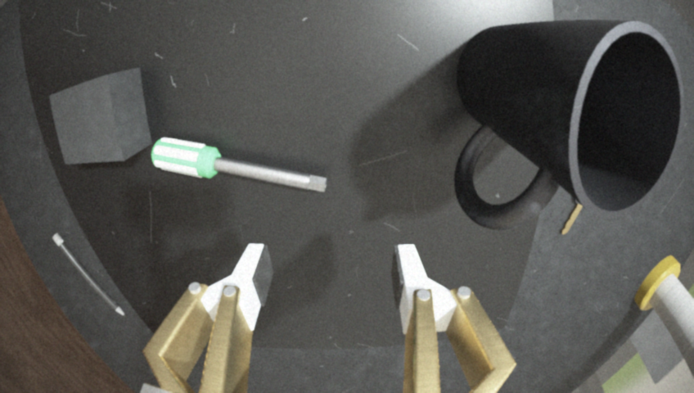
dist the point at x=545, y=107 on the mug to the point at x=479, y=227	140mm
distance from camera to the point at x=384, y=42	139mm
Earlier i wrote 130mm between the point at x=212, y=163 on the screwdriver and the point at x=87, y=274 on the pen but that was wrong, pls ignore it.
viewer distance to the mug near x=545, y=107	67mm
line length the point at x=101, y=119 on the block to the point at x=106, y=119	5mm
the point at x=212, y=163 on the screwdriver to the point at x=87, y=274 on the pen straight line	293mm
